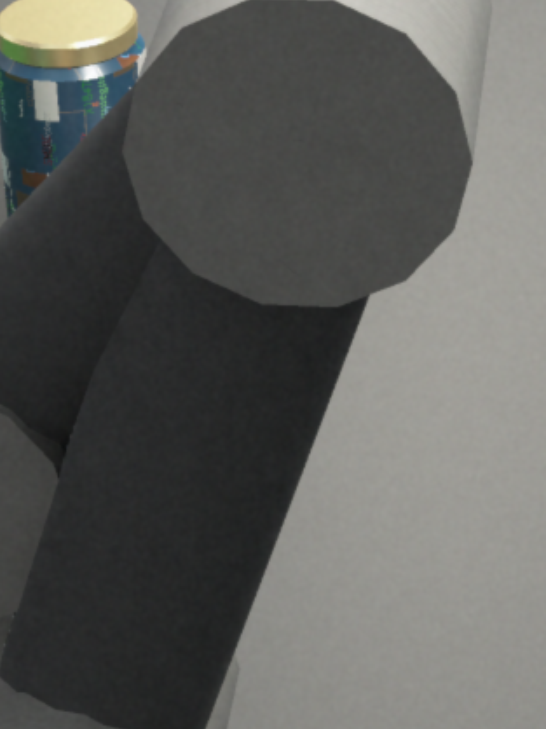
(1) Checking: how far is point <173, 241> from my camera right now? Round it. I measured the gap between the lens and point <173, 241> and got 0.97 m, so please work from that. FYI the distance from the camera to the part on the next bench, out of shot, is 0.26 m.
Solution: The camera is 0.97 m from point <173, 241>.
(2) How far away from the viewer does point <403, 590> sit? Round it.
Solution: Depth: 1.6 m.
